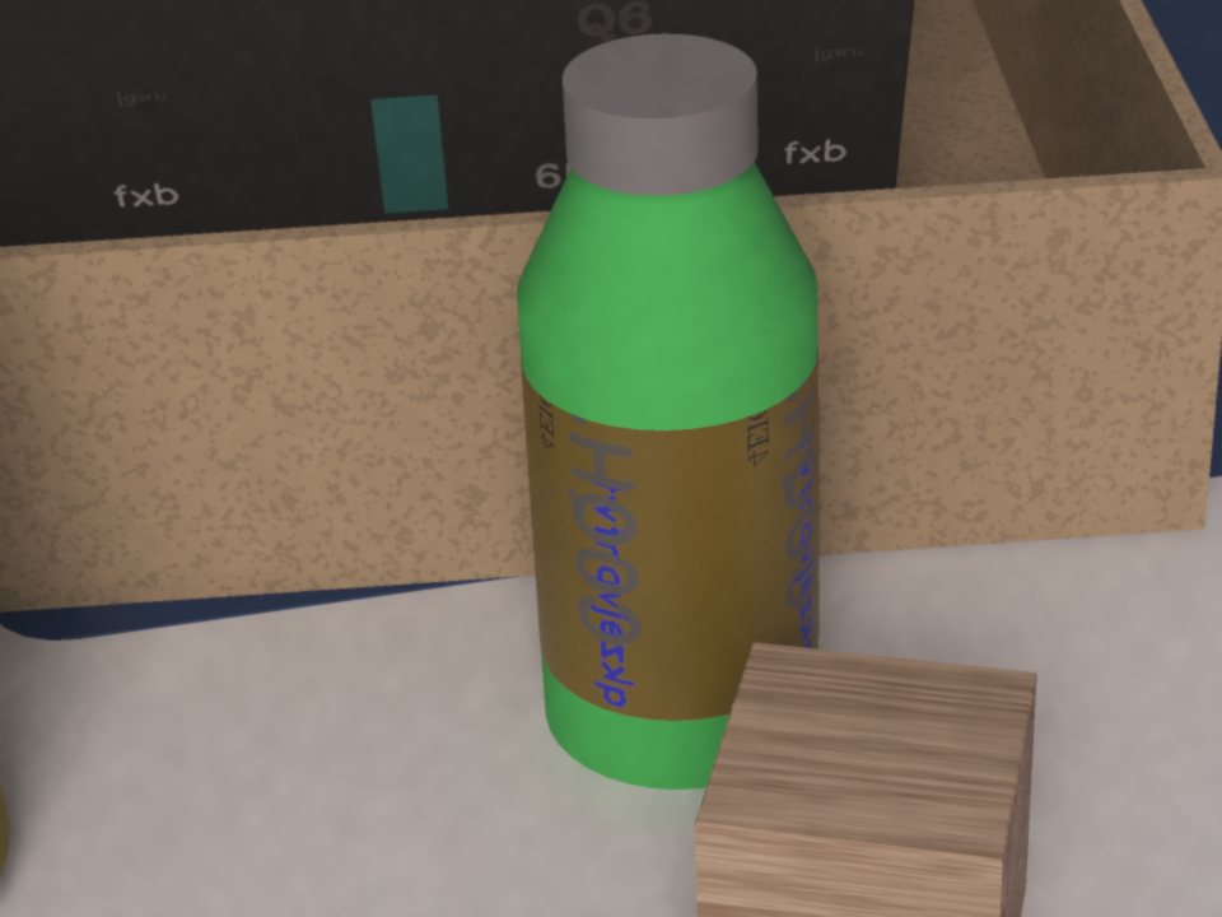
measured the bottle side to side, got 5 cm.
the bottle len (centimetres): 13
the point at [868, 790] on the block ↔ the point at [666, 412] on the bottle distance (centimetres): 7
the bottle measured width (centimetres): 5
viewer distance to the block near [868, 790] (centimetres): 44
